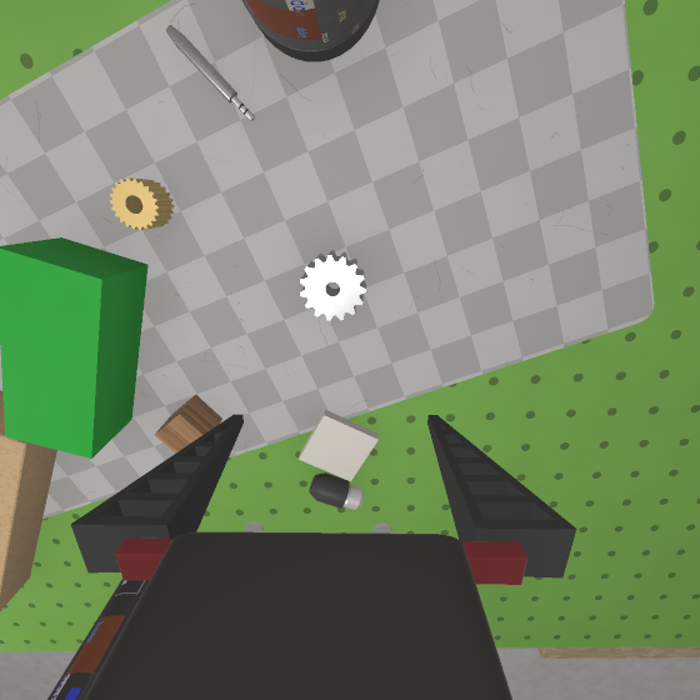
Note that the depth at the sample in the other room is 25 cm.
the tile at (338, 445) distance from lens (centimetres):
28
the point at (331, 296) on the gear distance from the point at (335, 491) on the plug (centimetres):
15
